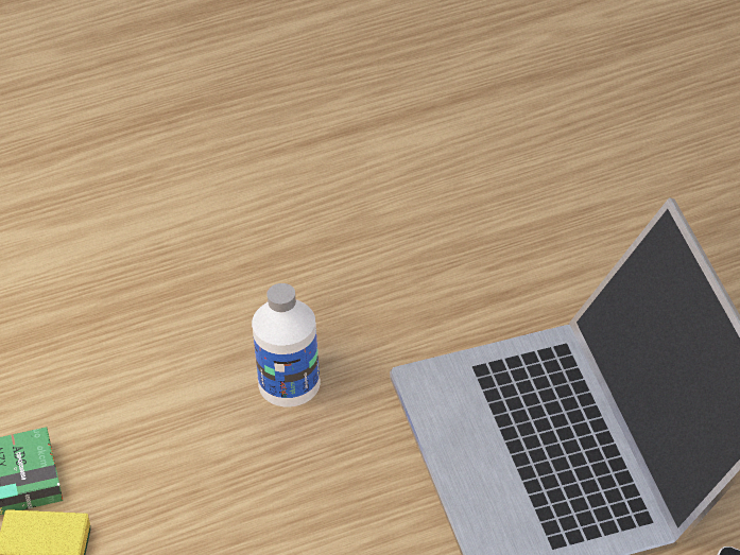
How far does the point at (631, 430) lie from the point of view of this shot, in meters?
2.35
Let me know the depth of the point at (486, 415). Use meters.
2.39
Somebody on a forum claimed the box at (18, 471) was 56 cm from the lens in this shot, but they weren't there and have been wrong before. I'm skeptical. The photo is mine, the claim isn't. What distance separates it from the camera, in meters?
2.33
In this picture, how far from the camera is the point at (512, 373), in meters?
2.43
